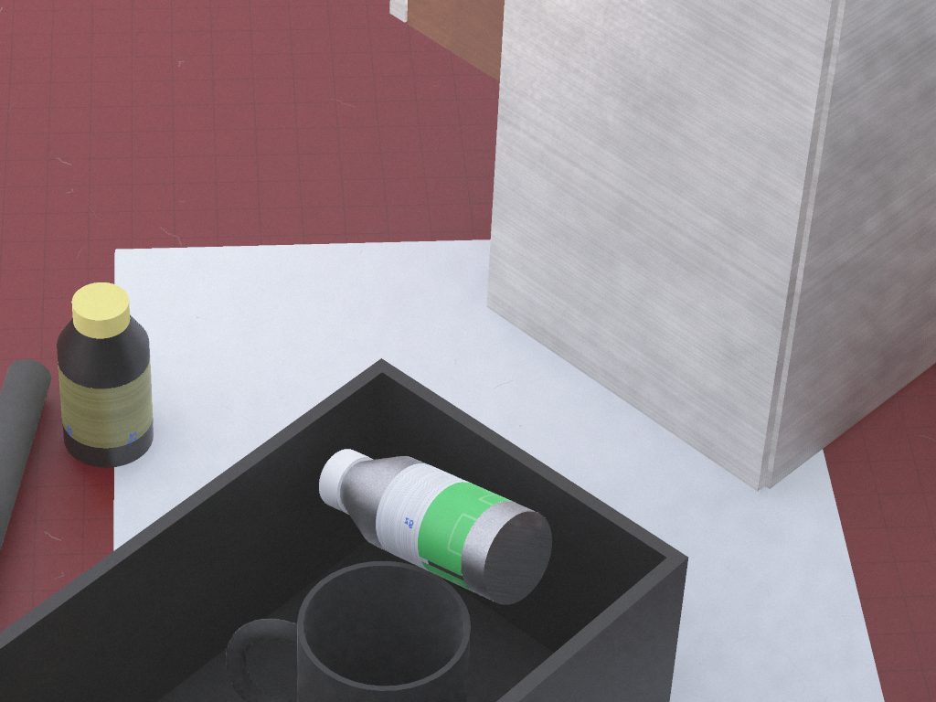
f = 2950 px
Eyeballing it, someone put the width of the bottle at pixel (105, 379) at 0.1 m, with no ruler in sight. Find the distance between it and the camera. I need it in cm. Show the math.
Real size ≈ 4.8 cm
Endpoints: (58, 377), (149, 372)
Size in the image = √((149 - 58)² + (377 - 372)²) = 91 px
Distance from the camera = focal length × real size / size in the image = 2950 × 4.8 / 91 = 155.6 cm
